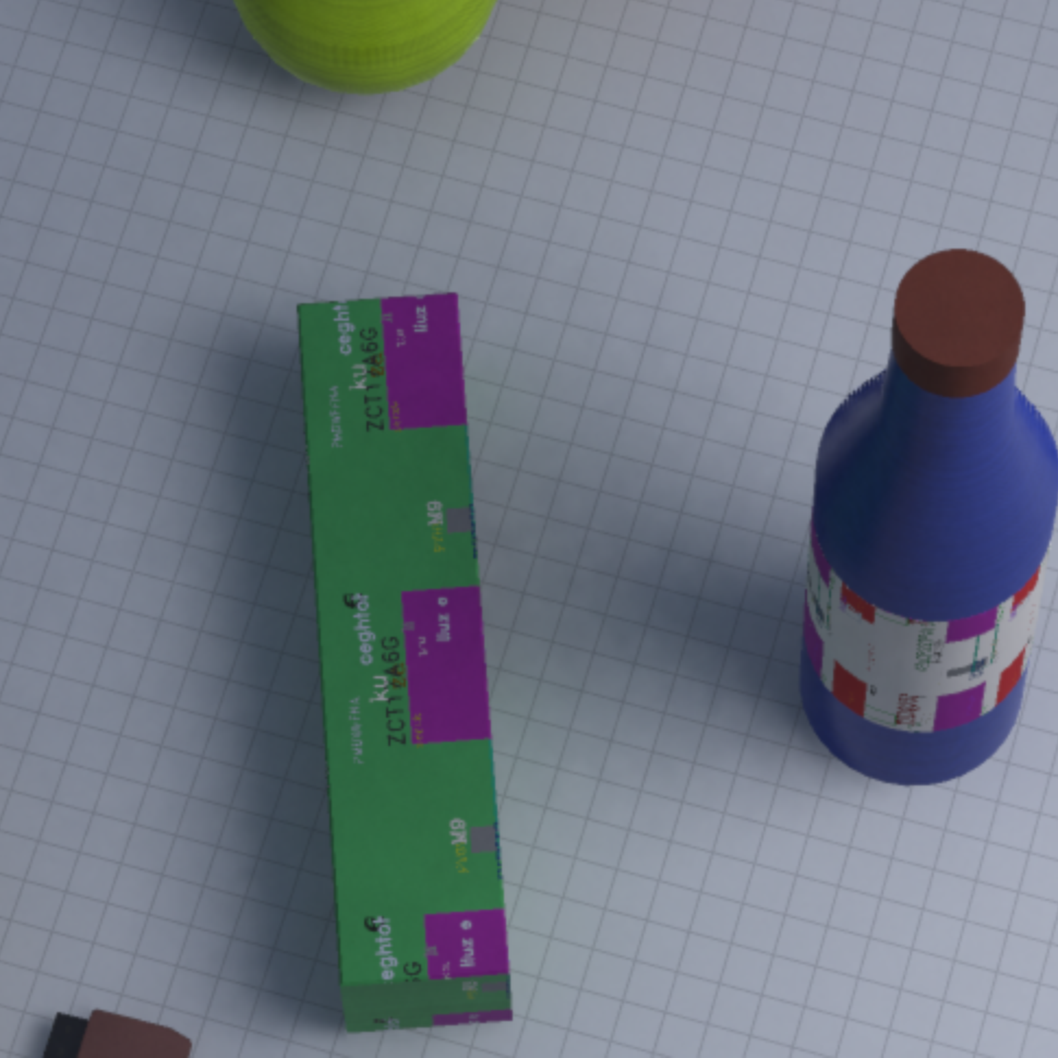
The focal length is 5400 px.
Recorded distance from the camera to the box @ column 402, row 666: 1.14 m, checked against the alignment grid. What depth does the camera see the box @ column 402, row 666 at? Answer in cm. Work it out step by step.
Distance from the camera = 114.0 cm (given)
No estimate is needed, so the answer is 114.0 cm.
